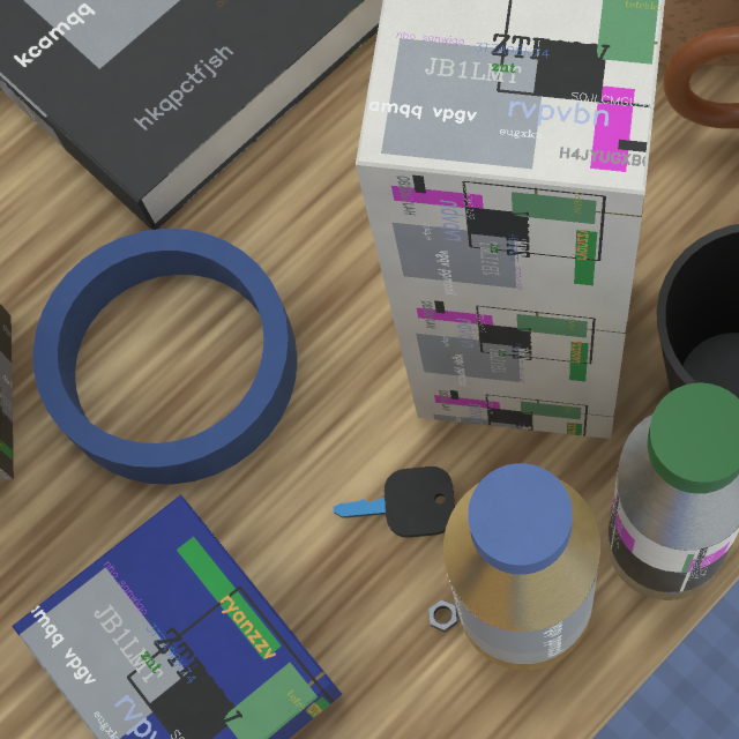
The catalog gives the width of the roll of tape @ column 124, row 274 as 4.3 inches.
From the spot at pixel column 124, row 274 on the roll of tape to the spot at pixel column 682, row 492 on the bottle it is 11.4 inches.
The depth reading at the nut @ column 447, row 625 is 25.7 inches.
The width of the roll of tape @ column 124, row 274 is 4.3 inches.
